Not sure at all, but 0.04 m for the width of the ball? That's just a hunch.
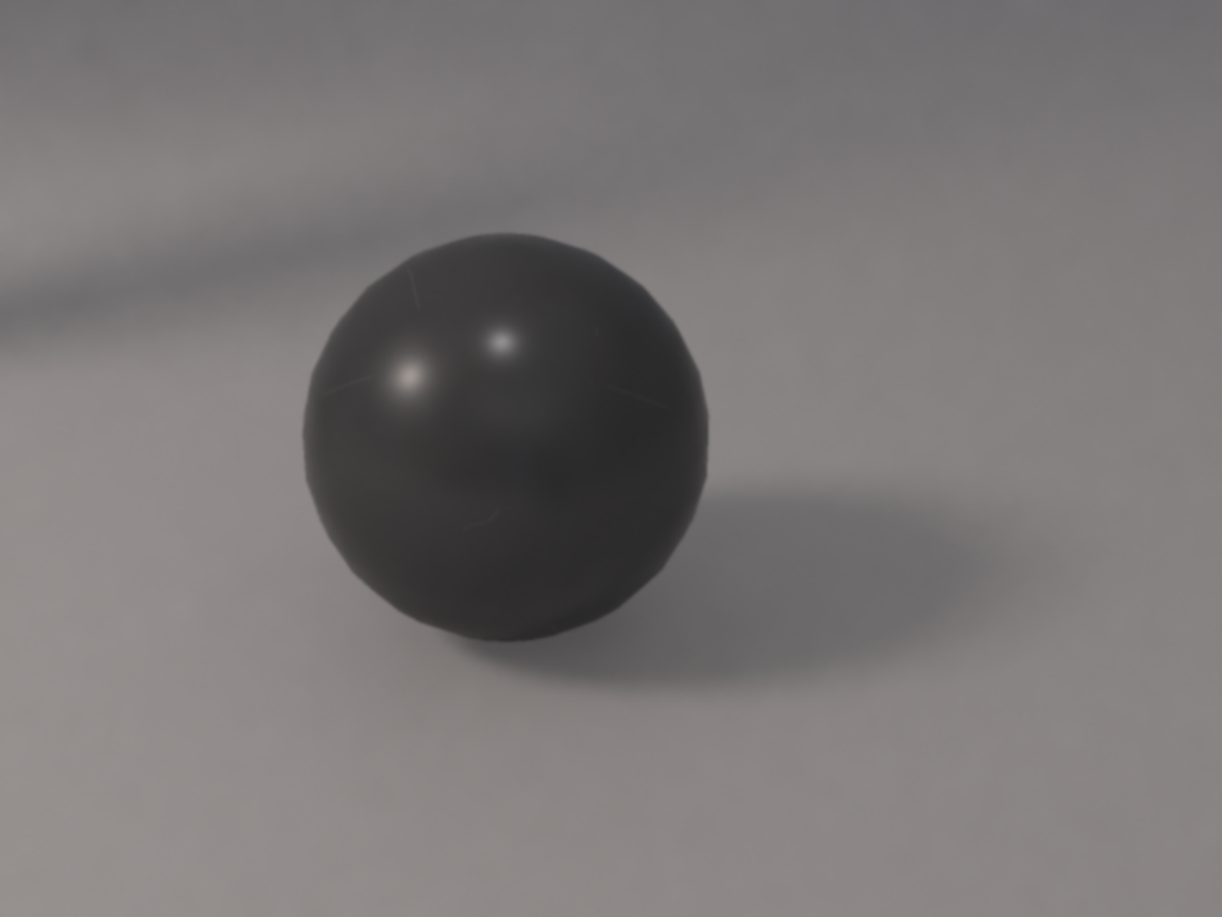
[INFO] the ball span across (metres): 0.063
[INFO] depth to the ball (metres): 0.223
